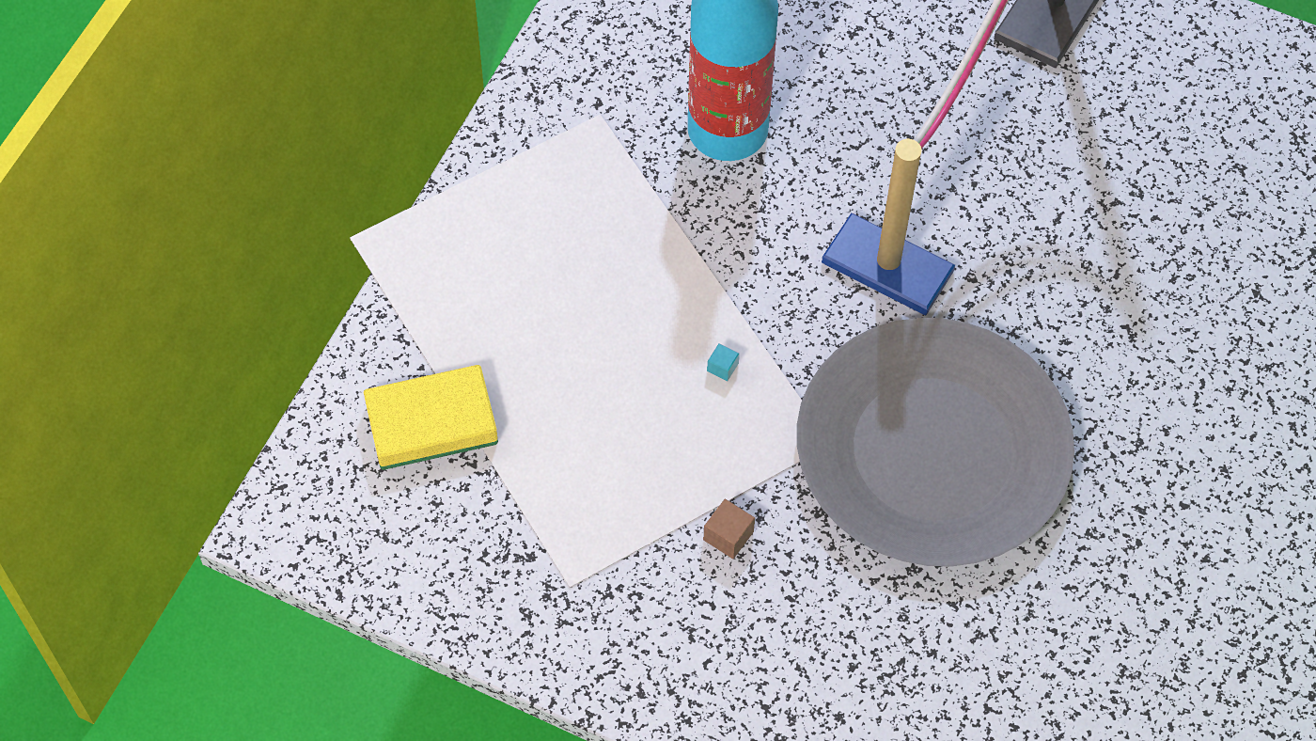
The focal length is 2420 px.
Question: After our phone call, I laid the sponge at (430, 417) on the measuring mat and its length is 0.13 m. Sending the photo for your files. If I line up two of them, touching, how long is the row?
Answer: It works out to 0.26 m.

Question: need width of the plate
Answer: 0.3 m wide.

